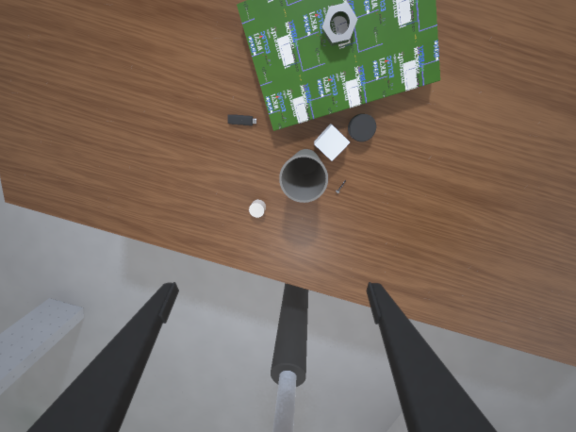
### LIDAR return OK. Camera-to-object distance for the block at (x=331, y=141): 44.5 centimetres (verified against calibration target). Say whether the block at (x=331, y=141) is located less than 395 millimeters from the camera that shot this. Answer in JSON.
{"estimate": false}

